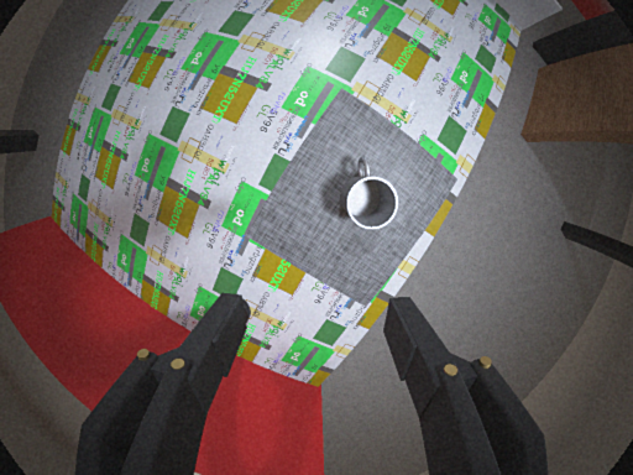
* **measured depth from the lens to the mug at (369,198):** 47 cm
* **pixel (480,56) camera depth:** 36.8 cm
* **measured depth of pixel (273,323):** 55.6 cm
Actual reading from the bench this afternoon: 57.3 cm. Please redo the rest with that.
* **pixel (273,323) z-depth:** 57.3 cm
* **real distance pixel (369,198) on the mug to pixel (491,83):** 49 cm
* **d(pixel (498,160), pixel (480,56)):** 117.6 cm
